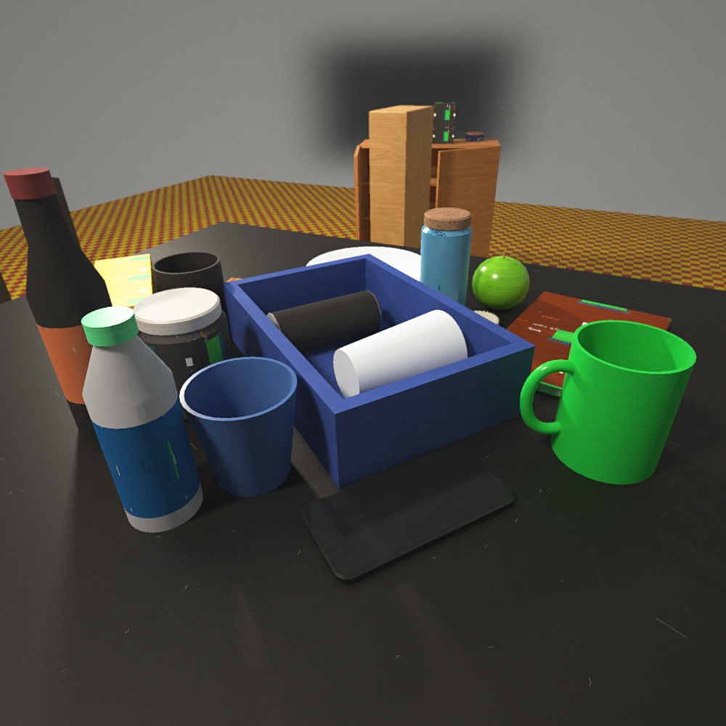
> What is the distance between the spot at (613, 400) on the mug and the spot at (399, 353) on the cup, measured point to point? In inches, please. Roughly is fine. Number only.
7
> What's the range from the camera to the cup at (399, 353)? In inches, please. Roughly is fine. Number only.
18
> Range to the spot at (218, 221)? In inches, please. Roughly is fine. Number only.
174
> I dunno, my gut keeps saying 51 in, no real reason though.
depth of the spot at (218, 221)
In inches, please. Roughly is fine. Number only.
174
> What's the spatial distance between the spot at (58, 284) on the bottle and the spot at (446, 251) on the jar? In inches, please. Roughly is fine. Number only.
16
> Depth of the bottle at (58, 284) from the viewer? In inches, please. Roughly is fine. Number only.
16
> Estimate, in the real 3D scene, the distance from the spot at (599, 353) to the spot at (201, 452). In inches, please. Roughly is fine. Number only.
14
